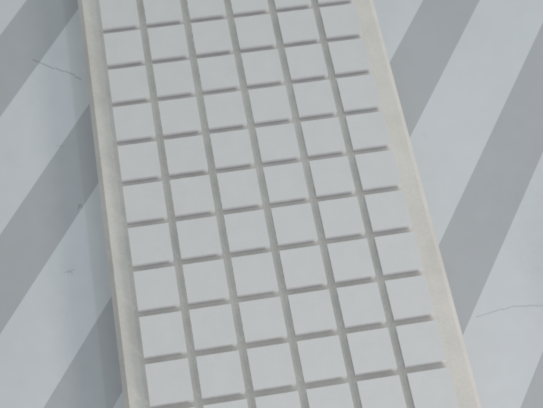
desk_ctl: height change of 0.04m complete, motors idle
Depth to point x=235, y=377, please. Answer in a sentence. Relative to the camera, point x=235, y=377 sits at a depth of 0.416m.
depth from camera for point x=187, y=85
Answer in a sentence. The camera sees point x=187, y=85 at a depth of 0.476m.
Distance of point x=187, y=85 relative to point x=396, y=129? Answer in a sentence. The Euclidean distance from point x=396, y=129 to point x=187, y=85 measures 0.09m.
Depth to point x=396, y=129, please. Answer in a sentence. The depth of point x=396, y=129 is 0.472m.
